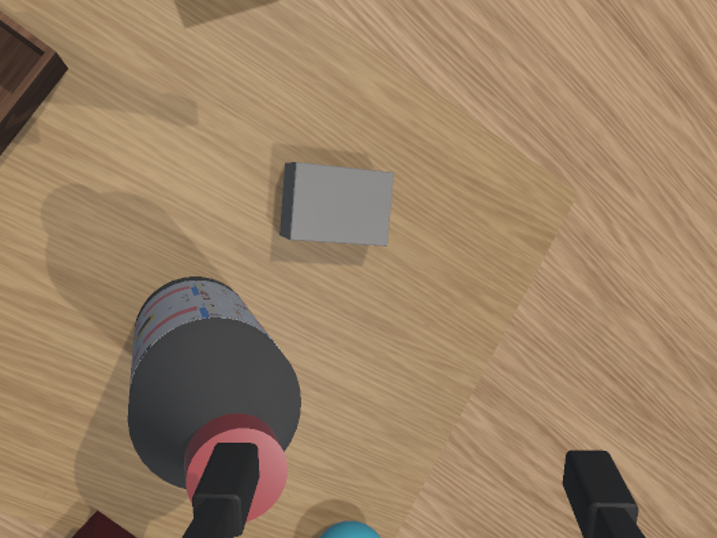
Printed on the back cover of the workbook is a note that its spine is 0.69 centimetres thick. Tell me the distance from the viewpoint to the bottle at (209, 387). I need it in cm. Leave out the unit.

22.1

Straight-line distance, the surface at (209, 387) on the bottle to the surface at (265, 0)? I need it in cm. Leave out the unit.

23.8

